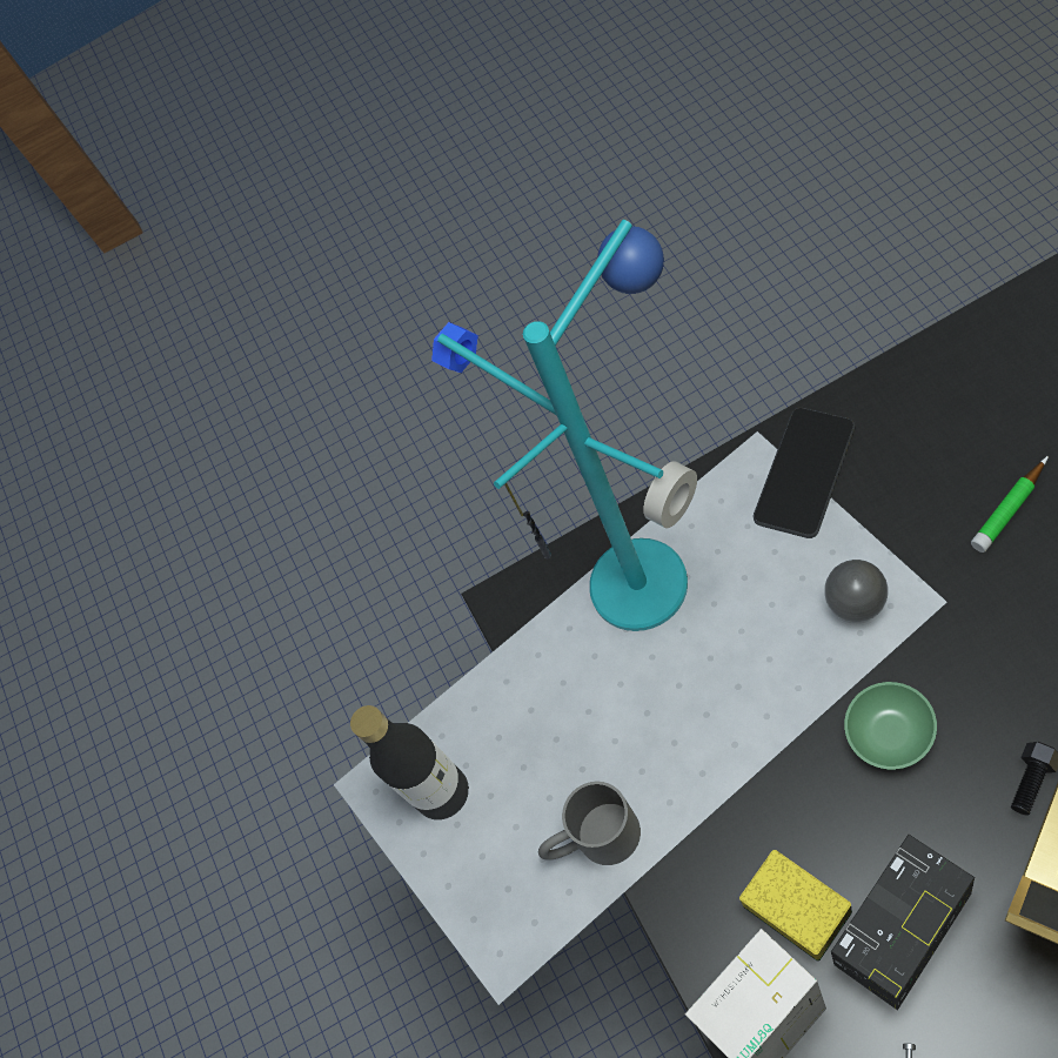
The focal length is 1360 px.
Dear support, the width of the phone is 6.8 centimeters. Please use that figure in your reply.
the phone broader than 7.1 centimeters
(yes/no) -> no
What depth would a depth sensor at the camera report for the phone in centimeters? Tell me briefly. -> That's 142.1 centimeters.
